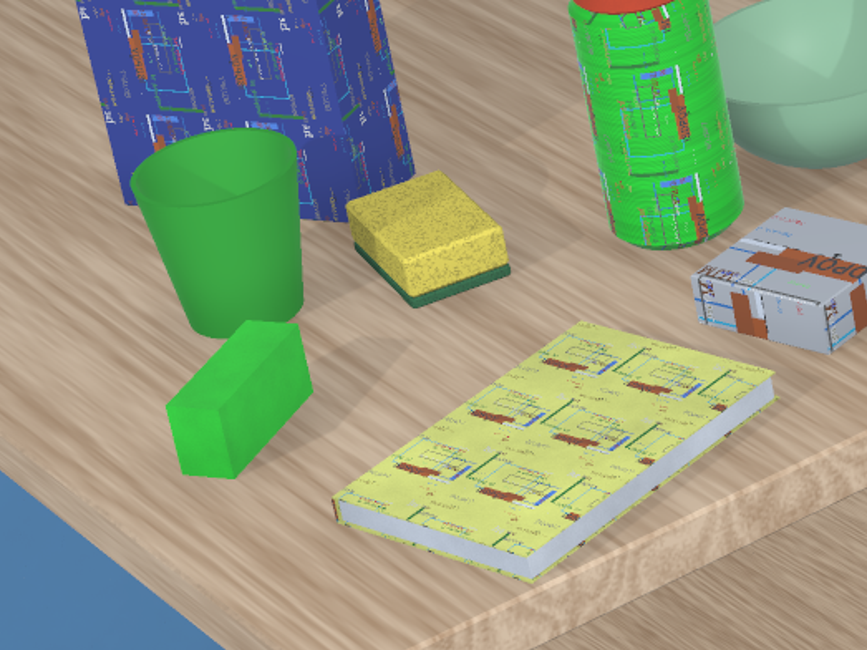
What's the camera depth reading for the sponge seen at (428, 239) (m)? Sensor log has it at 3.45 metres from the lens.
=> 3.45 metres.
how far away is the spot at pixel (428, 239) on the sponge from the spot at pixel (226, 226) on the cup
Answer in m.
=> 0.15 metres.
